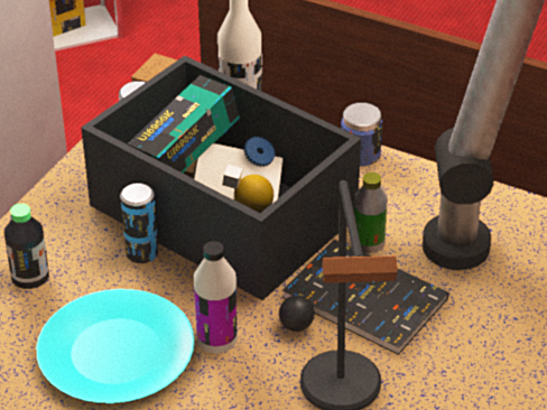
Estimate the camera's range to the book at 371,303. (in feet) 7.9
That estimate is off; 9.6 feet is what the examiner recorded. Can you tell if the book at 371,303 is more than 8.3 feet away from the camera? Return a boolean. true
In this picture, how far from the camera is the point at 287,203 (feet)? 9.4
